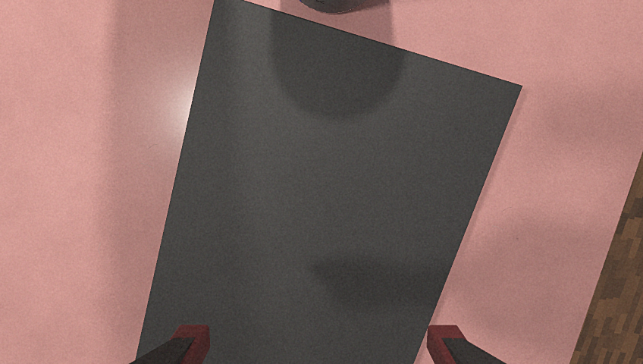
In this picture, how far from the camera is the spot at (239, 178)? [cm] 20.8cm.
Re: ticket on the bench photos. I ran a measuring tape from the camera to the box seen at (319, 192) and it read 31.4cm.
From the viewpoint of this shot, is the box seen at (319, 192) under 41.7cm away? Yes.
